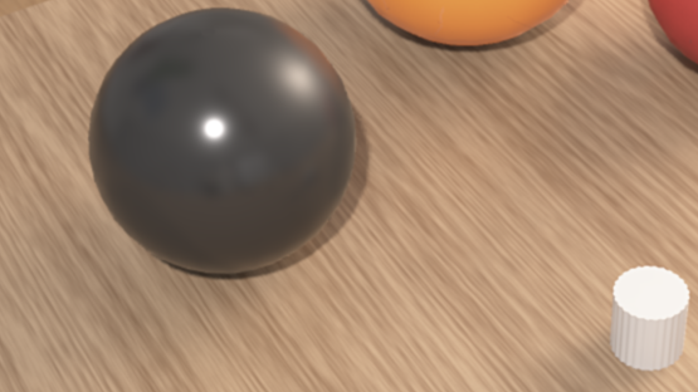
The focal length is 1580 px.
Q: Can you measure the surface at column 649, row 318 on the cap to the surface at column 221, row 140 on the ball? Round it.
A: 11 cm
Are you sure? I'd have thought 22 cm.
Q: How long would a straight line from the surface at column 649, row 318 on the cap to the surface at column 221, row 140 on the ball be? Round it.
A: 11 cm
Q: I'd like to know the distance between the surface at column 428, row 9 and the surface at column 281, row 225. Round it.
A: 10 cm
